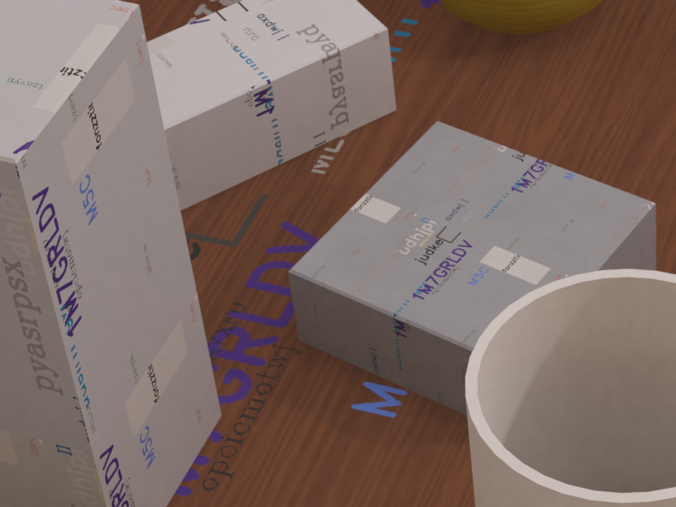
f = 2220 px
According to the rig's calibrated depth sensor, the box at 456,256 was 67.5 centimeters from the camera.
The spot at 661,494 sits 51.8 centimeters from the camera.
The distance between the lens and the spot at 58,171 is 55.1 centimeters.
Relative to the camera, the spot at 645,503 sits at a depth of 51.7 centimeters.
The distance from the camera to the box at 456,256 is 67.5 centimeters.
